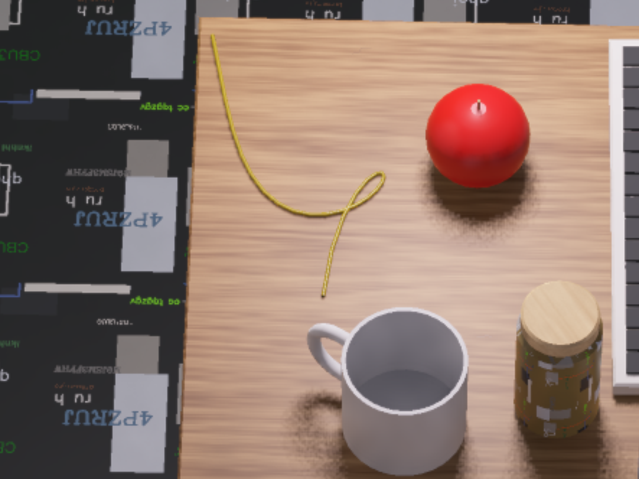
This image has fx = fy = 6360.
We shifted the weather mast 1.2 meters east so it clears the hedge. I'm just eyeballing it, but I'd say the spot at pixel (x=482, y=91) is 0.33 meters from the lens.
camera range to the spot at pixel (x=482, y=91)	4.6 meters.
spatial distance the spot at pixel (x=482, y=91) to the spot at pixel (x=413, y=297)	0.16 meters.
